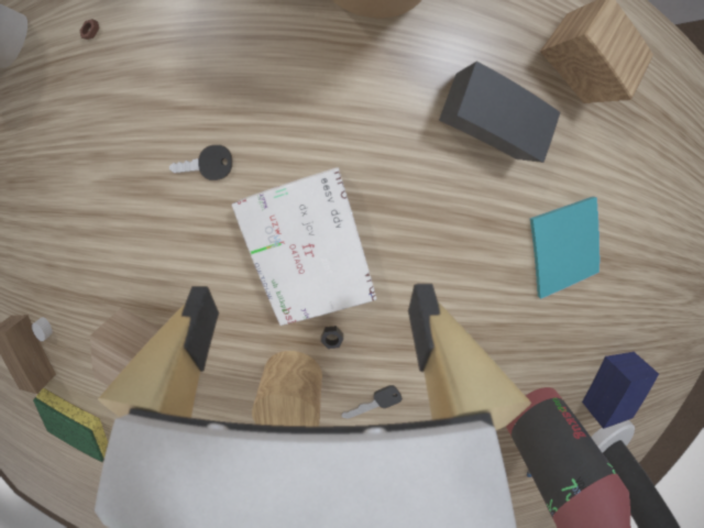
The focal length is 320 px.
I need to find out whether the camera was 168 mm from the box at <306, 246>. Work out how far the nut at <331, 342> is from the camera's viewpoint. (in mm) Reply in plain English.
It's about 200 mm away.

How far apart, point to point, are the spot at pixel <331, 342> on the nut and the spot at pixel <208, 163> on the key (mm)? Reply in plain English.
Straight line: 131 mm.

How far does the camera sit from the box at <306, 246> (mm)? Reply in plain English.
Its depth is about 160 mm.

